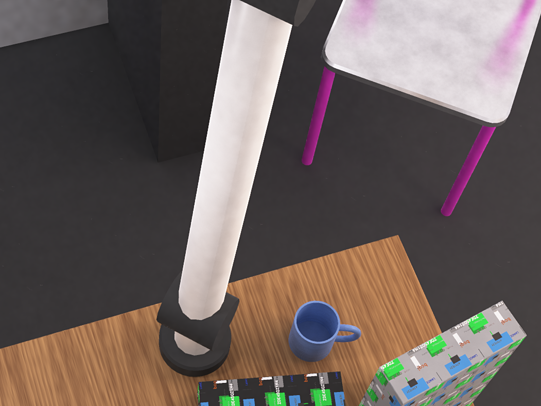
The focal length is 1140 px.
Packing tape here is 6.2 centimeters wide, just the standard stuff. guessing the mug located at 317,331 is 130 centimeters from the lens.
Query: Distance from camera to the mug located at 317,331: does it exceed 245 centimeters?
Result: nope
